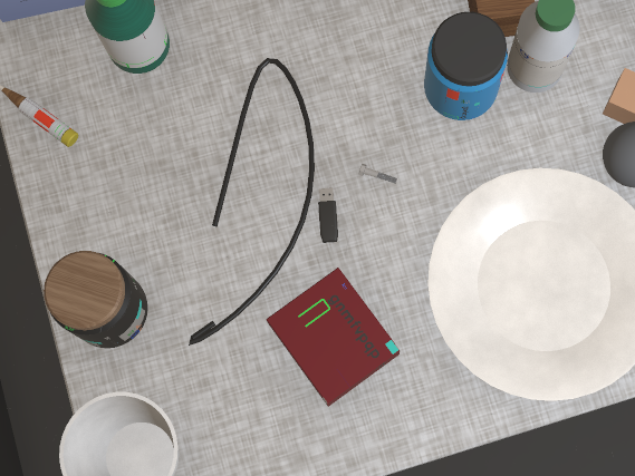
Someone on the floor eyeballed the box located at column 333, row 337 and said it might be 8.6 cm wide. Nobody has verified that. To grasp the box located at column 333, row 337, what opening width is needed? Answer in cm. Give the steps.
Distance from the camera: about 105.9 cm
Edges: (297, 362), (369, 310)
Span in the image = sqrt((369 - 297)^2 + (362 - 310)^2) = 89 px
Focal length: about 1280 px
True span = distance from the camera * span in the image / focal length = 105.9 * 89 / 1280 = 7.4 cm
